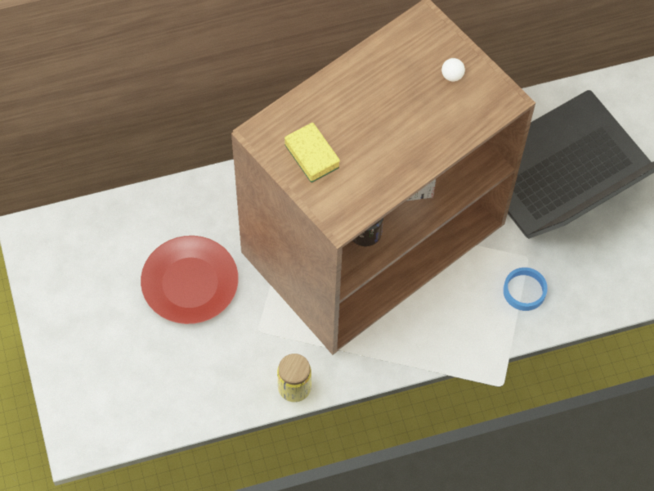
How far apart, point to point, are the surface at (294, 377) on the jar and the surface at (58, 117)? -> 2.6 ft
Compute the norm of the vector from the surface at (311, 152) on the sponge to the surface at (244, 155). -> 0.5 ft
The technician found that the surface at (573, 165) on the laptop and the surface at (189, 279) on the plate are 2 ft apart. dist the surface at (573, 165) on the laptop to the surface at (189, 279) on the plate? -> 2 ft
